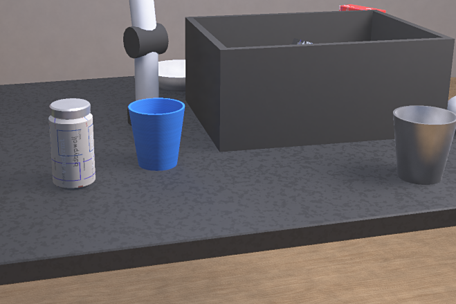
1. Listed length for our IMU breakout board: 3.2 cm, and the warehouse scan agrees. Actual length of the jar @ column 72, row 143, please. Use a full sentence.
The true length of the jar @ column 72, row 143, not its pixel size, is 12.9 cm.
